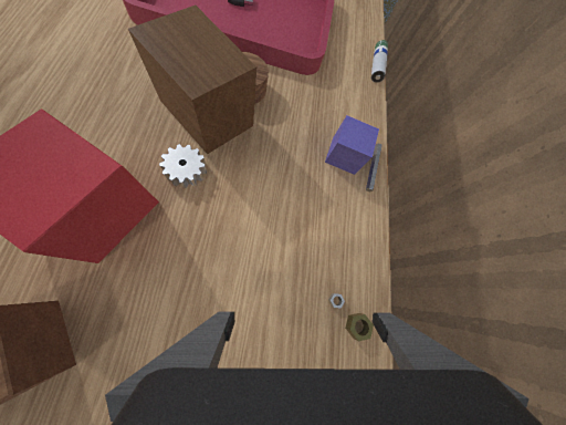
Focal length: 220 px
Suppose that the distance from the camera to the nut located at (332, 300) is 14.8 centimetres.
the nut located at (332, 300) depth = 14.8 centimetres
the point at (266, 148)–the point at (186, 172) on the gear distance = 6.5 centimetres
